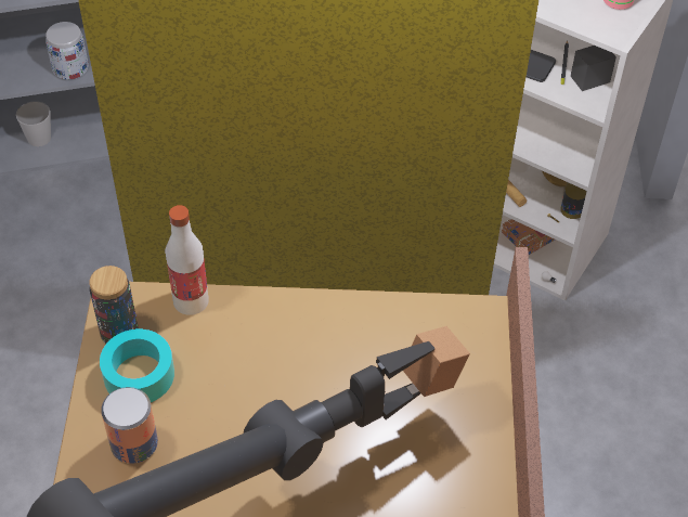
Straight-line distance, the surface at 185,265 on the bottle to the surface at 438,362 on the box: 0.44 m.
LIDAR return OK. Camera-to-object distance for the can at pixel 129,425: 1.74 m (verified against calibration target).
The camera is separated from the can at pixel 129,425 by 1.74 m.
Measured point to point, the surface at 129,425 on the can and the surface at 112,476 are 0.11 m apart.
